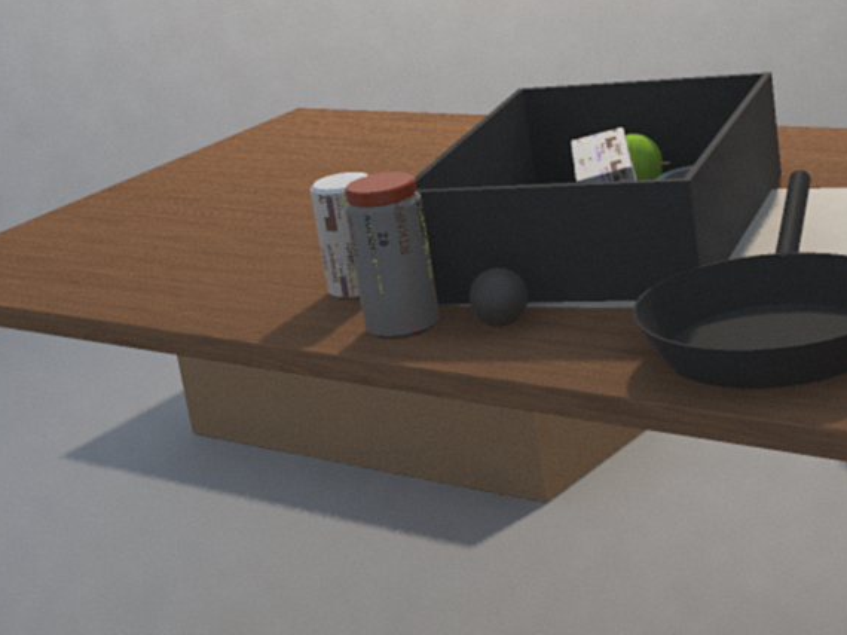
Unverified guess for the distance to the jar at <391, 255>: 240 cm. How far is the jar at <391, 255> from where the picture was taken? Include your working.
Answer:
Physical span: about 7.3 cm
Edge pixels: (353, 262), (428, 249)
Span in the image = sqrt((428 - 353)^2 + (262 - 249)^2) = 76 px
Focal length: about 1900 px
Distance from the camera = focal length * physical span / span in the image = 1900 * 7.3 / 76 = 182.5 cm
